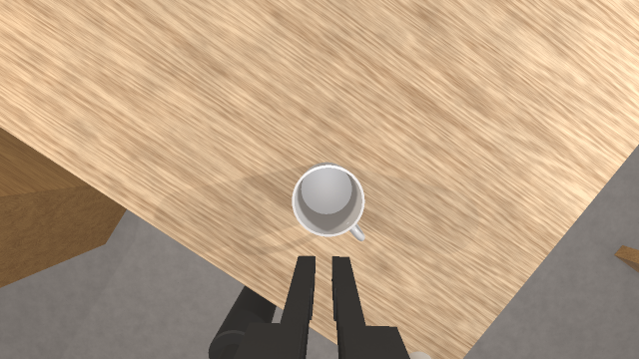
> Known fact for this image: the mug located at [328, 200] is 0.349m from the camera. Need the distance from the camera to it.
0.349m
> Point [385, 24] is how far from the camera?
0.328m
